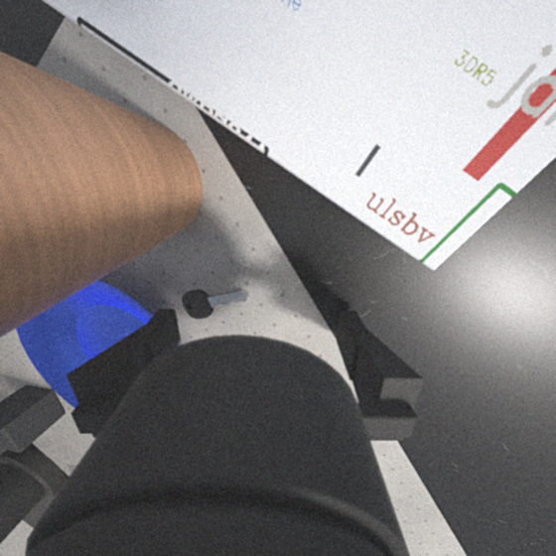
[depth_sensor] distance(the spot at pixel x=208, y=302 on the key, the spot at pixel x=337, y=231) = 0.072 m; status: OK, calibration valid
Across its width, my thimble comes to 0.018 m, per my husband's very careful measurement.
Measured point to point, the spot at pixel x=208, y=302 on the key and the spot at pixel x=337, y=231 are 0.072 m apart.
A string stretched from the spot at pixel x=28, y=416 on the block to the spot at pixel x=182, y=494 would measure 0.25 m.
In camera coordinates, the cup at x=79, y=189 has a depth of 0.049 m.
